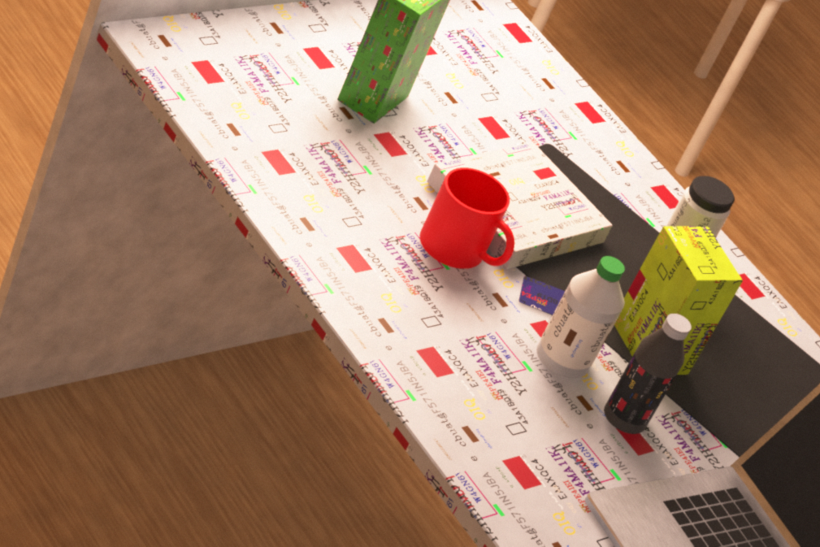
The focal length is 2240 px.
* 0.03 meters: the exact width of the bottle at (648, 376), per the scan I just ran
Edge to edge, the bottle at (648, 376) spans 0.03 meters.
